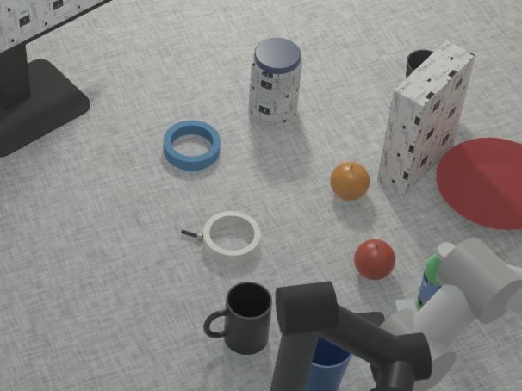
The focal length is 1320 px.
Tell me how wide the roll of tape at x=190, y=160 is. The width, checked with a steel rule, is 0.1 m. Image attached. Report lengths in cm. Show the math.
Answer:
Actual size = 10.0 cm, as given
Answer: 10.0 cm
